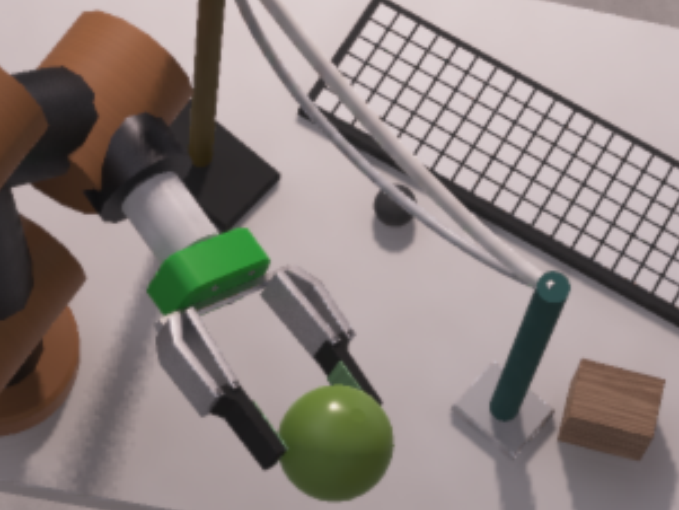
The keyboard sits 2.16 meters from the camera.
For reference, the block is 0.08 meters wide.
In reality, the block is 0.08 meters wide.
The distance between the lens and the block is 2.24 meters.
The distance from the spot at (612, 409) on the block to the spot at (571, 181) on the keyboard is 0.24 meters.
